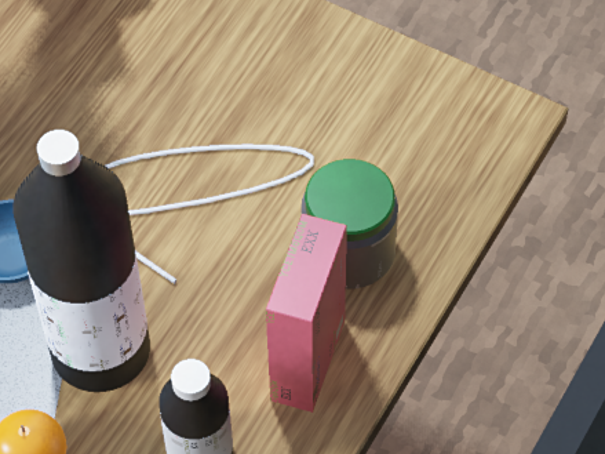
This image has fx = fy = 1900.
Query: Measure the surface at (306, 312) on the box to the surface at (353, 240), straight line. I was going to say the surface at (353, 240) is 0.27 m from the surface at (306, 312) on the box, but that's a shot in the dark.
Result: ~0.14 m.
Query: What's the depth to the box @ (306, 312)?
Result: ~1.5 m.
